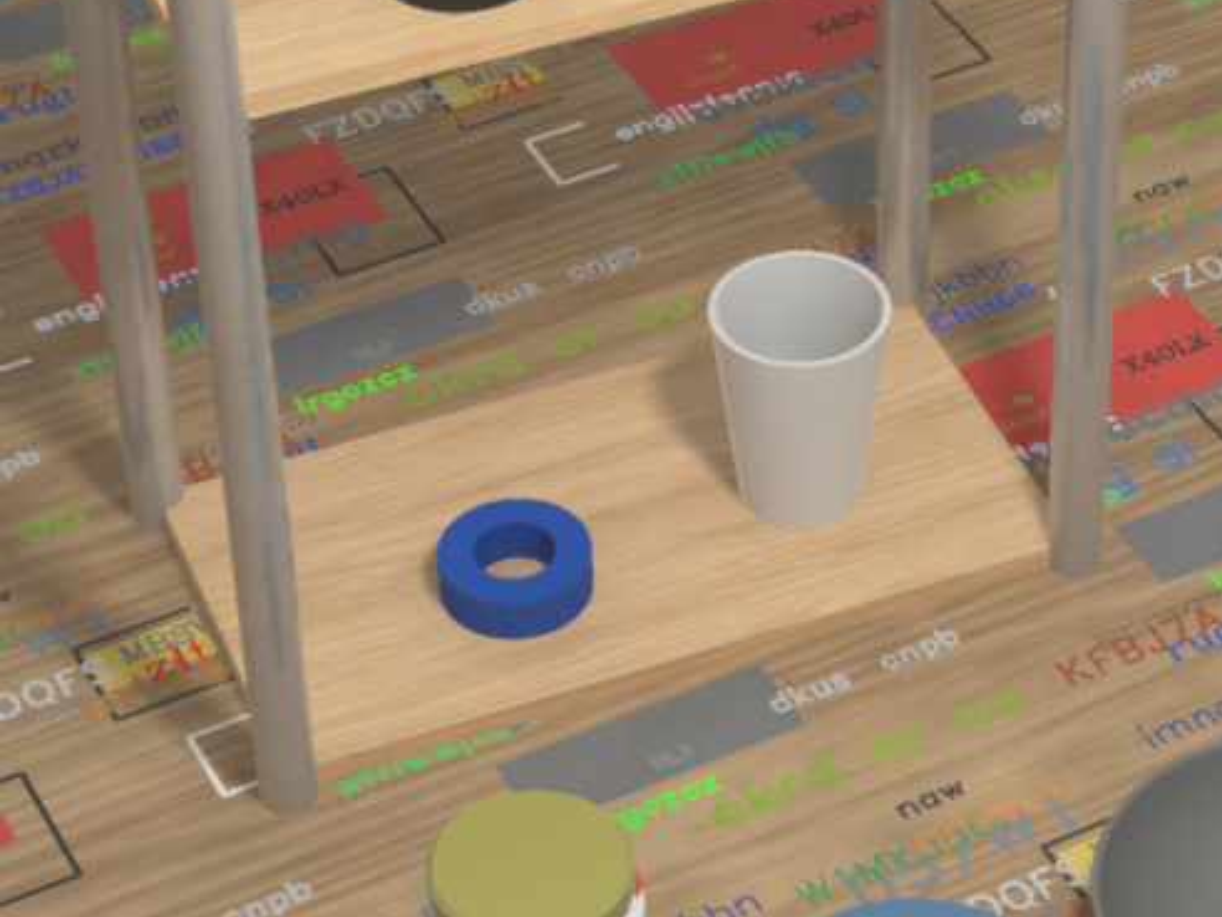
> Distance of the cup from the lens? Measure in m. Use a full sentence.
The distance from the camera to the cup is 1.71 meters.
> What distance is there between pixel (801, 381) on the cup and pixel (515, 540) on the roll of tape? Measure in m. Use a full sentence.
Going straight from pixel (801, 381) on the cup to pixel (515, 540) on the roll of tape covers 0.13 meters.
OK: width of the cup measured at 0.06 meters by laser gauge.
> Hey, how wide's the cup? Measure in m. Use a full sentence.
Measured across, the cup comes to 0.06 meters.
